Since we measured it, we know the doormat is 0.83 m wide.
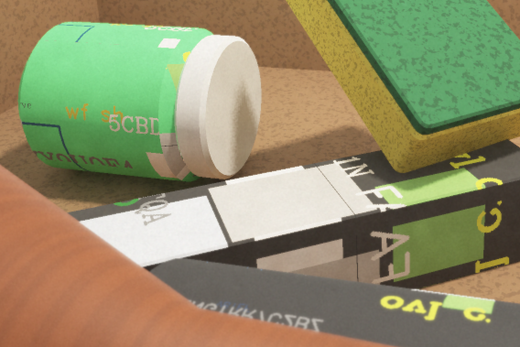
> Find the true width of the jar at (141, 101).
Roughly 0.07 m
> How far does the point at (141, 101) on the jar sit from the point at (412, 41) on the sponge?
Roughly 0.124 m
